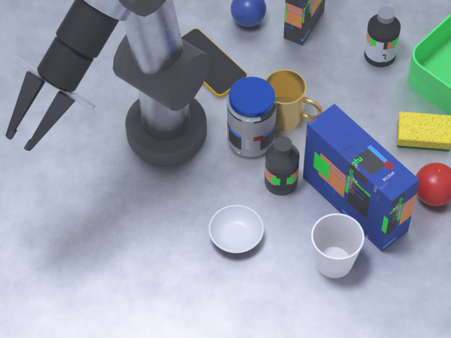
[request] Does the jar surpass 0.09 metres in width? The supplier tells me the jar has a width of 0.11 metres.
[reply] Yes.
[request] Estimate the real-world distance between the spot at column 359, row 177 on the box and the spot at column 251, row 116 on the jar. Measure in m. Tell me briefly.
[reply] Straight line: 0.3 metres.
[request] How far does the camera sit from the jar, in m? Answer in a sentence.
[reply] The depth is 2.95 metres.
